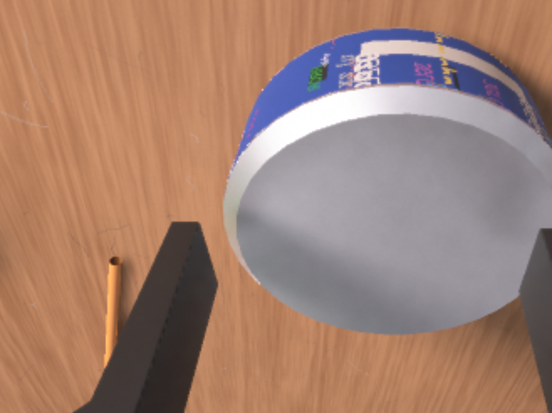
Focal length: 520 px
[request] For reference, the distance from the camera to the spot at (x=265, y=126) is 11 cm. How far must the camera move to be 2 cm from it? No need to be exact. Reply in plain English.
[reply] That comes to 9 cm.
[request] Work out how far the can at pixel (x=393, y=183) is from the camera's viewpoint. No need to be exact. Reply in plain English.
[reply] The range from the camera to the can at pixel (x=393, y=183) is 11 cm.
